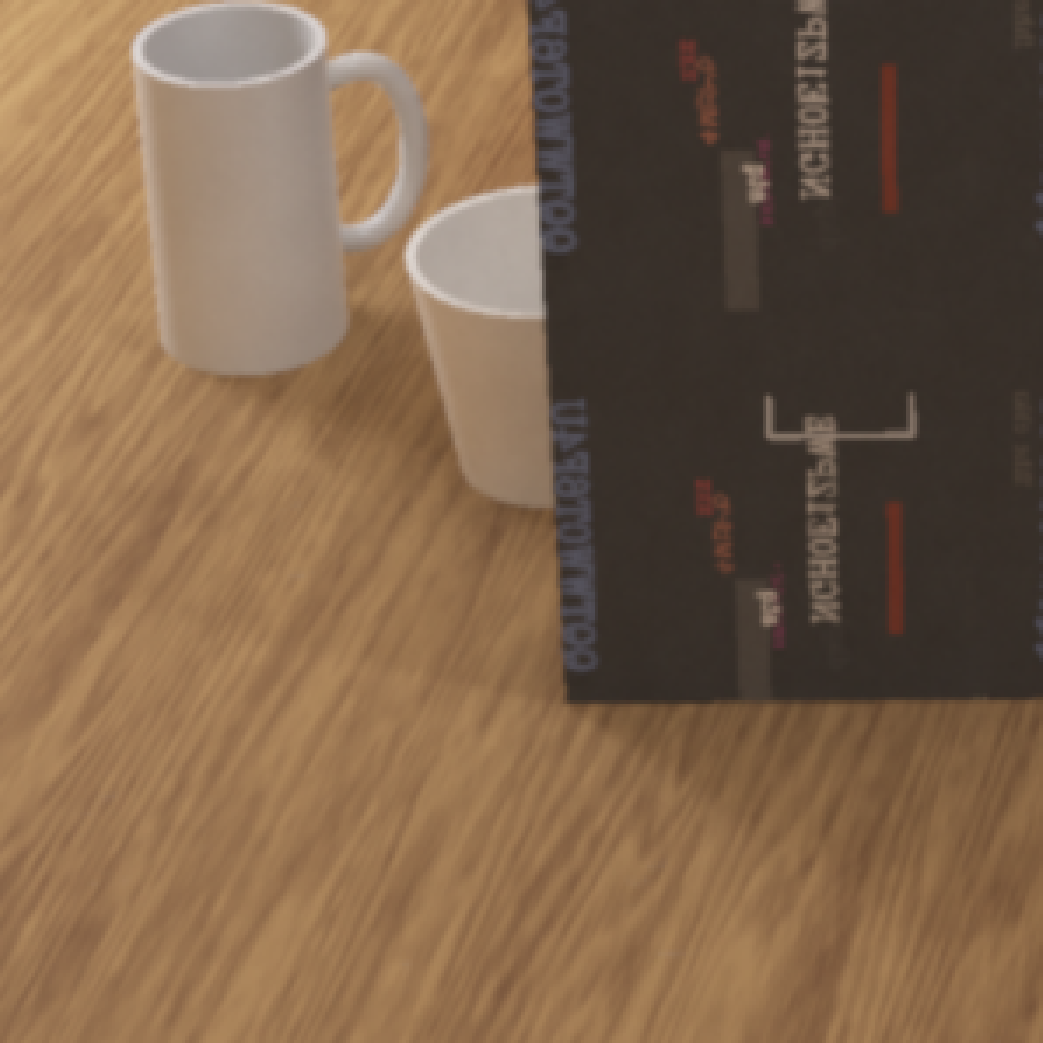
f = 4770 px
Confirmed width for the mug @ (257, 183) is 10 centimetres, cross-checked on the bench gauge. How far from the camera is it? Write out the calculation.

Physical size = 10.0 cm (from the question)
Endpoints: (147, 198), (426, 170)
Size in the image = sqrt((426 - 147)^2 + (198 - 170)^2) = 280 px
Depth = focal length * physical size / size in the image = 4770 * 10.0 / 280 = 170.4 cm
